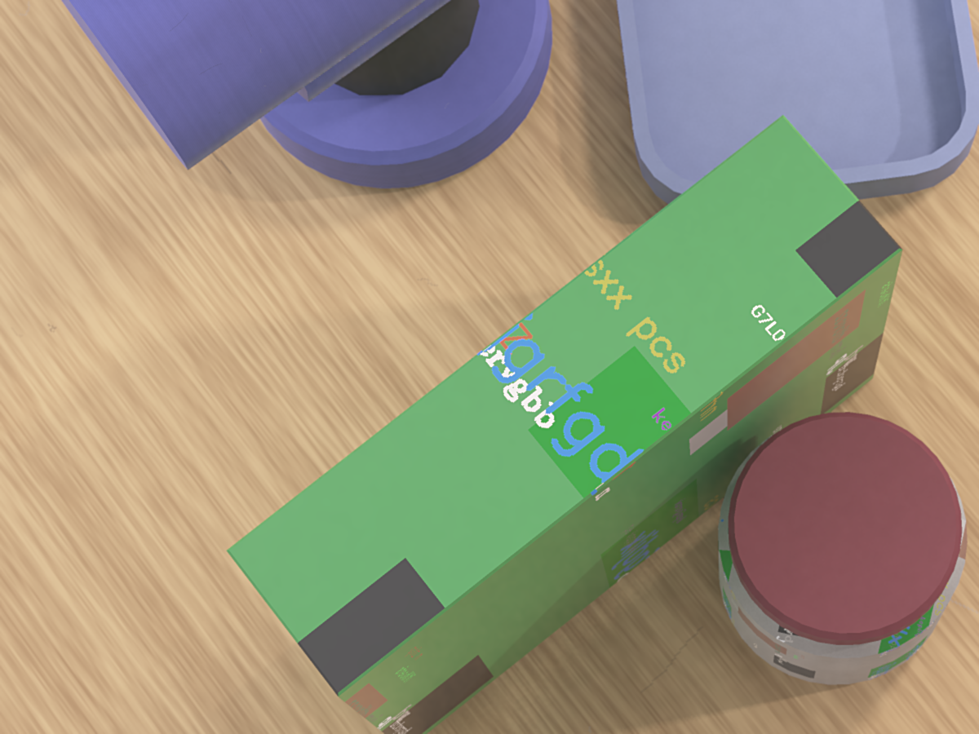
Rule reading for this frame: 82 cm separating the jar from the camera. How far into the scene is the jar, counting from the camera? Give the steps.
Distance = 82.0 cm (given)
There's nothing to calculate: the depth is 82.0 cm.
